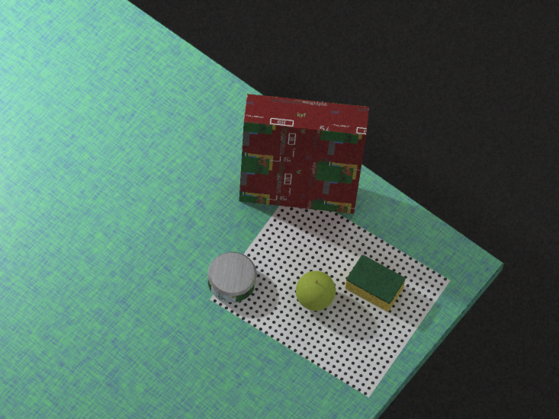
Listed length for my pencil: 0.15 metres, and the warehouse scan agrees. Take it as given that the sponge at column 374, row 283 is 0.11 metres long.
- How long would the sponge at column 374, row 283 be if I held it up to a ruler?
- 0.11 metres
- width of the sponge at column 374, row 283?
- 0.08 metres
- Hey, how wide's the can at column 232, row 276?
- 0.1 metres
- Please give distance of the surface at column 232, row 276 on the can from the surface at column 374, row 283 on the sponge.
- 0.29 metres
